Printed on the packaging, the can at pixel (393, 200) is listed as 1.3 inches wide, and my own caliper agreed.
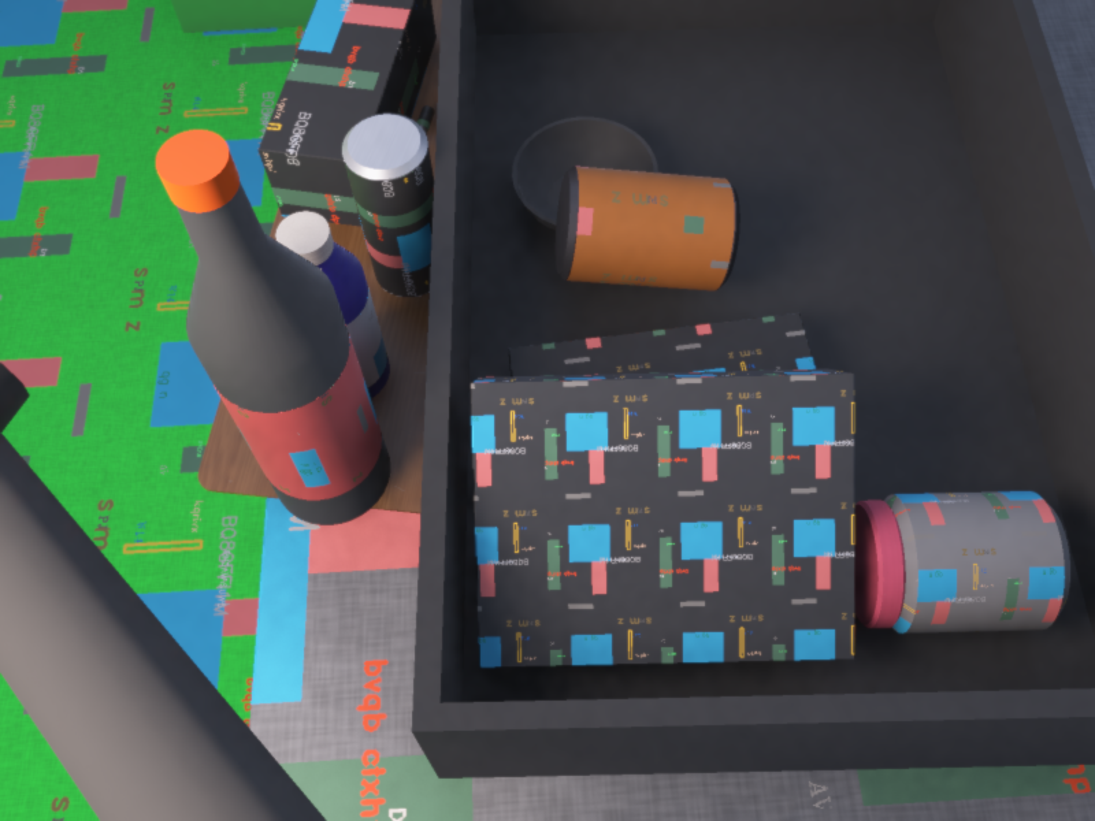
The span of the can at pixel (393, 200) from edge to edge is 1.3 inches.
